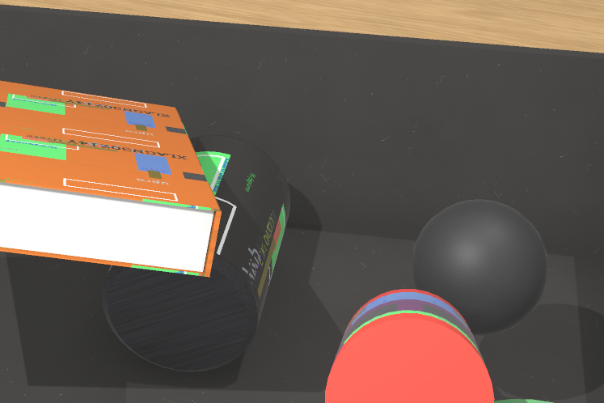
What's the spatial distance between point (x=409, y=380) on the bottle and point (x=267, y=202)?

Roughly 24.8 cm in a straight line.

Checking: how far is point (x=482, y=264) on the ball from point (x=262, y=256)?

It's about 13 cm.

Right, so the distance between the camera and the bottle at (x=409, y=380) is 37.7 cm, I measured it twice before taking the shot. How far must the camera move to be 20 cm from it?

It works out to 17.7 cm.

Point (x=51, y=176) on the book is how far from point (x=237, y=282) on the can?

It comes to 12.6 cm.

